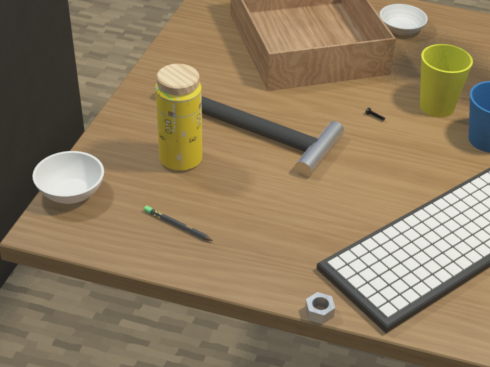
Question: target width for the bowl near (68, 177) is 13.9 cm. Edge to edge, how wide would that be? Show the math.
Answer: Distance ~ 119.5 cm
Endpoints: (33, 177), (102, 177)
Size in pixels = 102 - 33 = 69 px
Focal length ~ 890 px
Actual size = distance * size in pixels / focal length = 119.5 * 69 / 890 = 9.3 cm
